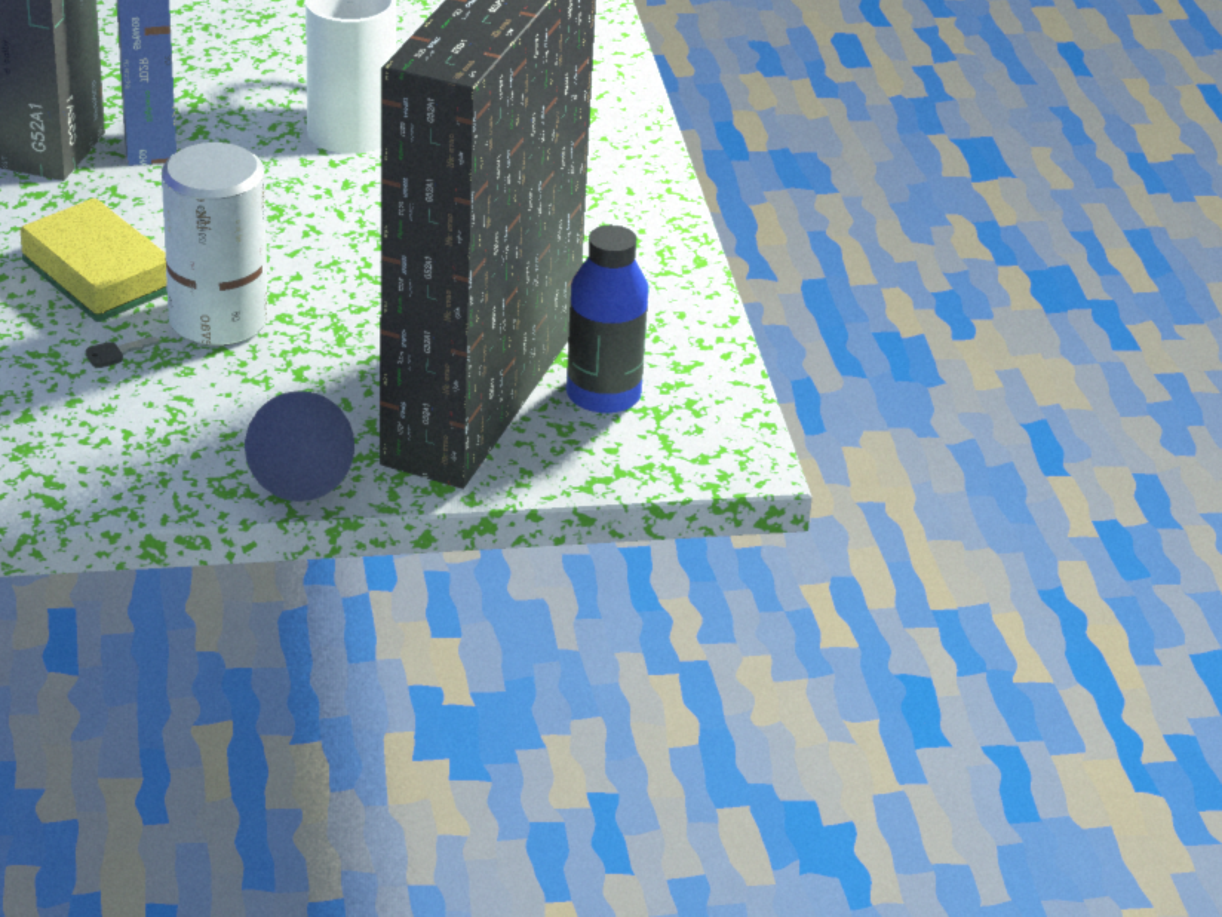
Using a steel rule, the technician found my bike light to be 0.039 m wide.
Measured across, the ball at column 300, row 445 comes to 0.06 m.
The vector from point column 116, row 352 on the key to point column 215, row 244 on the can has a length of 0.1 m.
